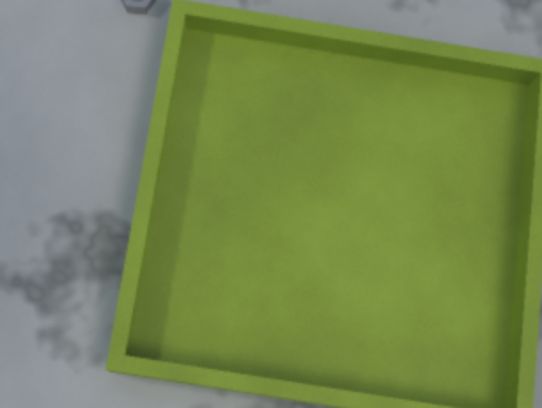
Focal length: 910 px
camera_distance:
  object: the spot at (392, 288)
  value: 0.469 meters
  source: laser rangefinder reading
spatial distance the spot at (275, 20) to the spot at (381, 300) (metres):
0.155
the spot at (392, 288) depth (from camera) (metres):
0.469
